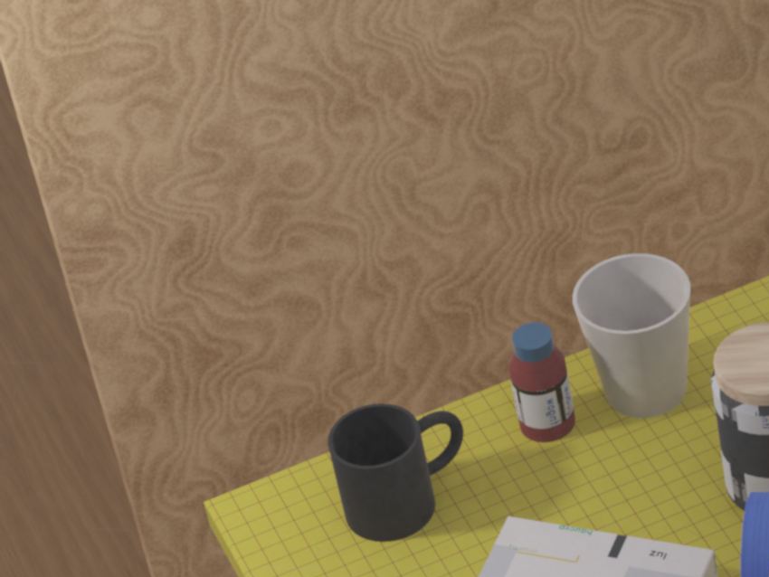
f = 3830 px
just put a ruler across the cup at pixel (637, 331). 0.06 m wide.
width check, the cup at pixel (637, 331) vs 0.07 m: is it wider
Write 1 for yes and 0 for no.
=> 0
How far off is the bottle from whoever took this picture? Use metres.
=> 2.2 m.
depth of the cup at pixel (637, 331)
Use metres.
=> Depth: 2.18 m.
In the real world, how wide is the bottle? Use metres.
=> 0.03 m
